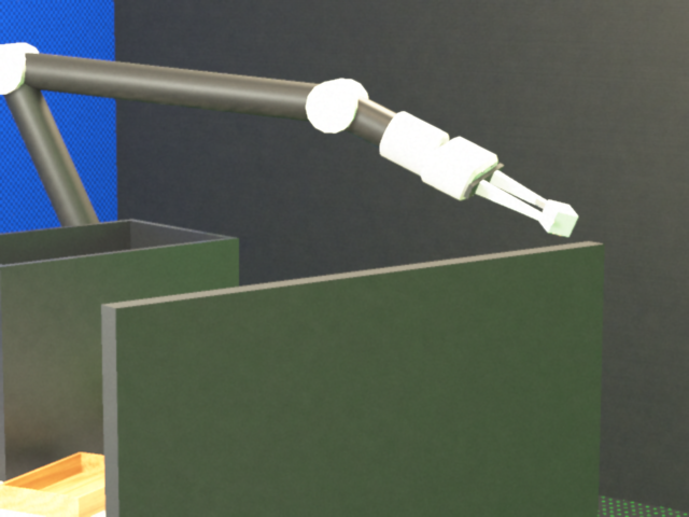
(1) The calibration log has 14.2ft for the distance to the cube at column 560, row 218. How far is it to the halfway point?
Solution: 7.1ft.
